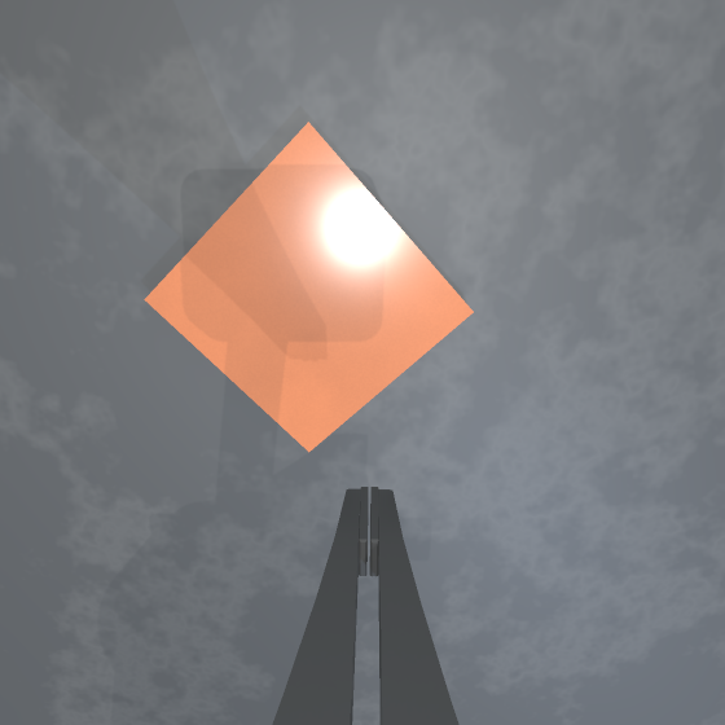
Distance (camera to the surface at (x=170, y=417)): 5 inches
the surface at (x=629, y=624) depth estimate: 6 inches.
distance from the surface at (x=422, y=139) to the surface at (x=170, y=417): 4 inches.
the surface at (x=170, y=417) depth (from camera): 5 inches.
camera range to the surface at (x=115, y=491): 5 inches.
